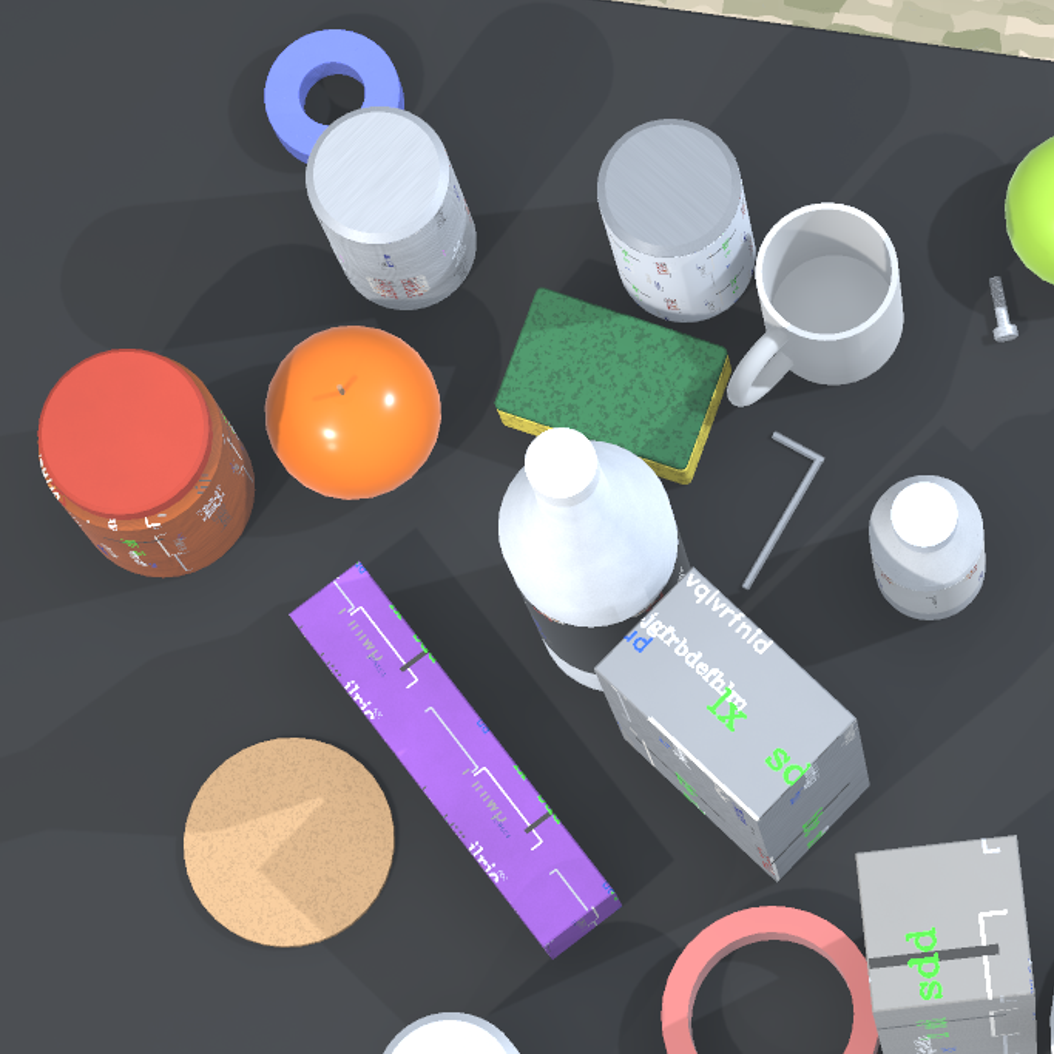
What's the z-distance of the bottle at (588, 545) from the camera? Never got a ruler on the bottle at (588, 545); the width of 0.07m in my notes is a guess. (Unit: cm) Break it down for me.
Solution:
Actual size ≈ 8.4 cm
Opposite edges: (505, 495), (655, 603)
Size in pixels = √((655 − 505)² + (603 − 495)²) = 185 px
Focal length ≈ 5220 px
Distance from the camera = focal length × actual size / size in pixels = 5220 × 8.4 / 185 = 237.0 cm
